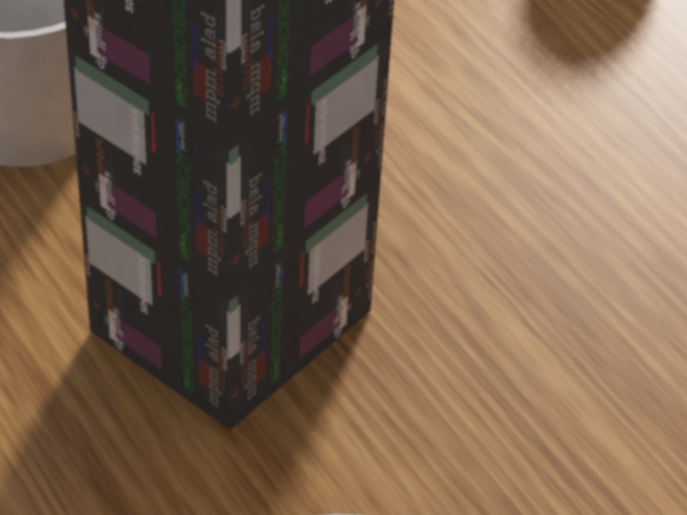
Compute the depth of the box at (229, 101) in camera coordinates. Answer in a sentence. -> The depth is 54.2 centimetres.
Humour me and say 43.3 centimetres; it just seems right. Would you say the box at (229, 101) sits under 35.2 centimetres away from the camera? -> no
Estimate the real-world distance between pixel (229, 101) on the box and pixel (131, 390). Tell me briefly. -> Looks like 15.6 centimetres.
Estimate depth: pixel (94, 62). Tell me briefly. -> Depth: 57.9 centimetres.
